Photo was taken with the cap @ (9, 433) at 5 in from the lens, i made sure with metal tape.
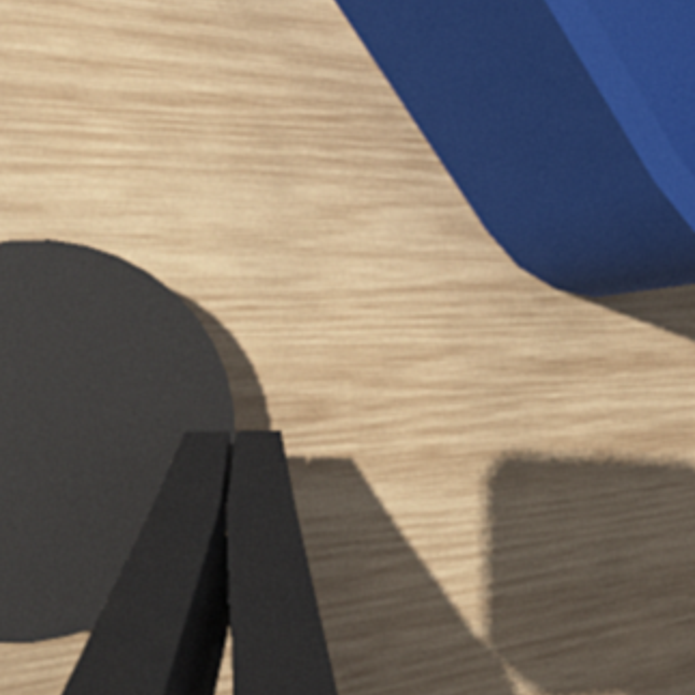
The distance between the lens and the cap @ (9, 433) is 5 in.
